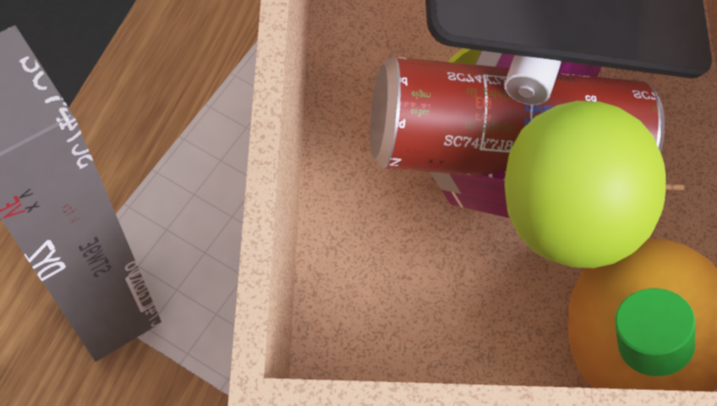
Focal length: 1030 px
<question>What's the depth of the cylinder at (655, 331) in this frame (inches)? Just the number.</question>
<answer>16.6</answer>
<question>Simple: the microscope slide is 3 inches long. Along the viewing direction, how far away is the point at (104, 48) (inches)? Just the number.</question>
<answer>52.2</answer>
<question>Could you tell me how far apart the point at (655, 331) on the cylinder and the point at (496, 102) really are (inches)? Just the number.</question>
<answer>5</answer>
